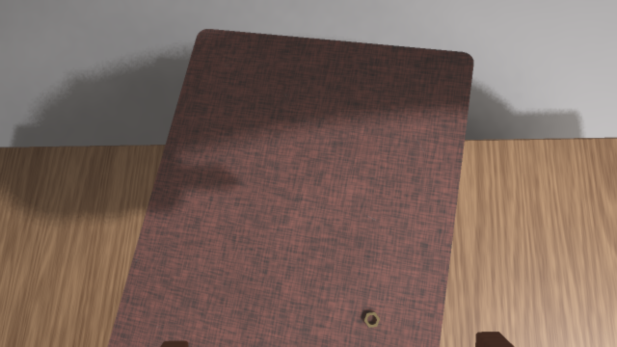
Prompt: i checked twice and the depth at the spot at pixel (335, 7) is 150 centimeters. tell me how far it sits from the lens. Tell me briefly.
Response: 150 centimeters, as you mentioned.

